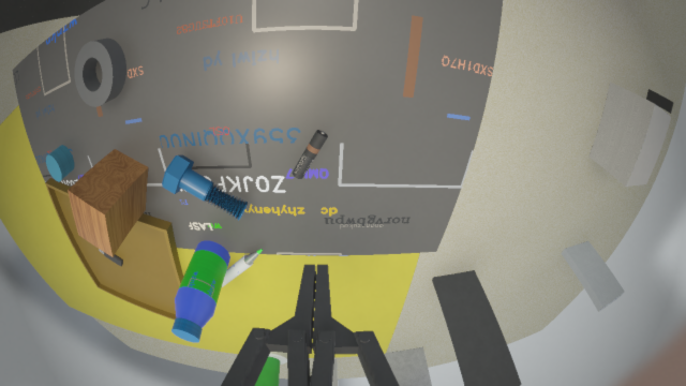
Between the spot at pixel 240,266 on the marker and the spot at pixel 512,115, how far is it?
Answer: 1324 mm
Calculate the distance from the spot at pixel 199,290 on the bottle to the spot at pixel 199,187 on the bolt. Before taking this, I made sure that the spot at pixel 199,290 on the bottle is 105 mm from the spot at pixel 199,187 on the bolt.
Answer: 105 mm
